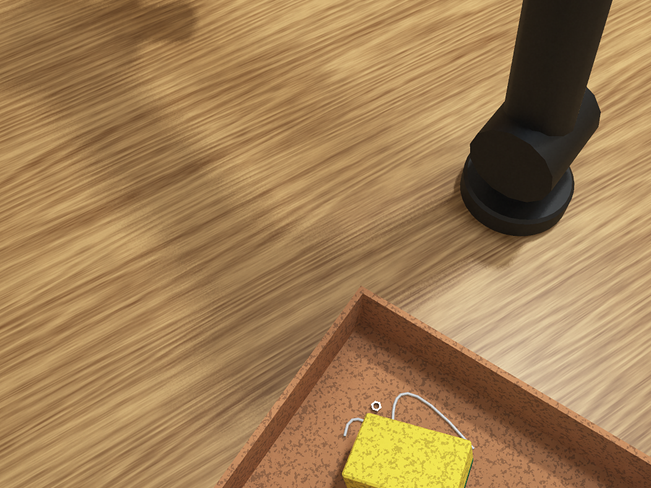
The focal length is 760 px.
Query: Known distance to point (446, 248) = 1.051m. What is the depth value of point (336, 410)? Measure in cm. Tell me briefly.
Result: Depth: 93.2cm.
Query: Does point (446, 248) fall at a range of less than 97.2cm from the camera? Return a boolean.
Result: False
